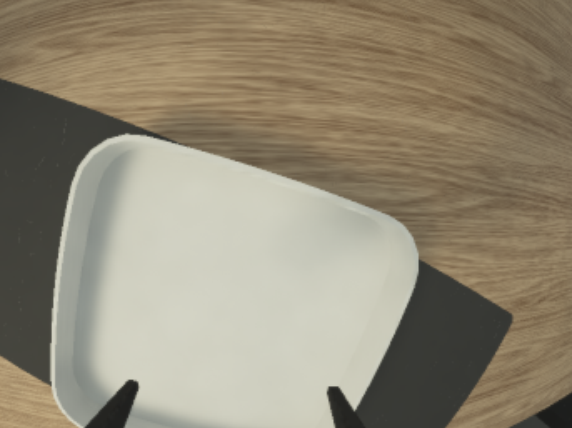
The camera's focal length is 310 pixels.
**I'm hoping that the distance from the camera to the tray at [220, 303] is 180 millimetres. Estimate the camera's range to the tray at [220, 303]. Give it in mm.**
approximately 234 millimetres

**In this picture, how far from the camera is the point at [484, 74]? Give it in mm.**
approximately 263 millimetres

